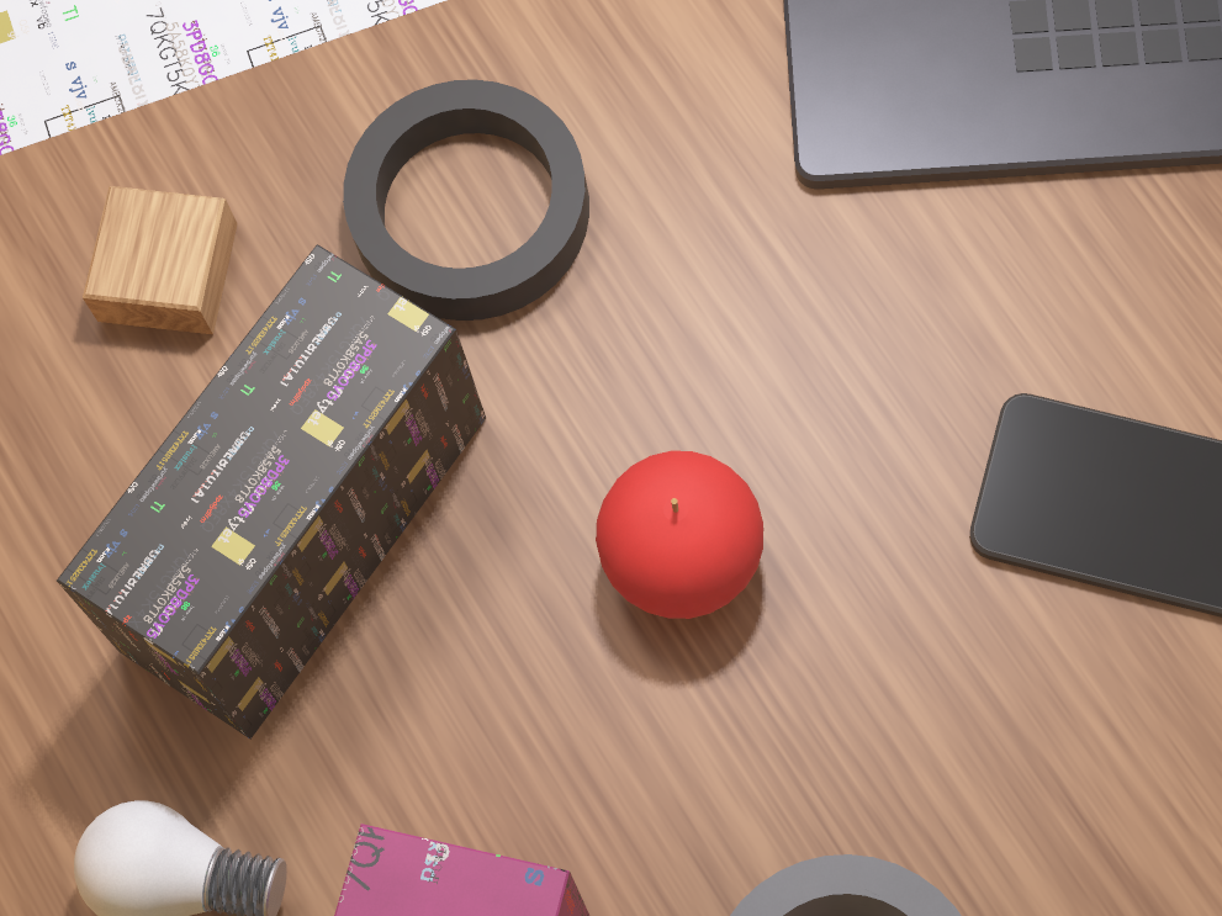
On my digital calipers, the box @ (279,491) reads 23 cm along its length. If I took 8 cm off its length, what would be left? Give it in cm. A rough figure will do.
15

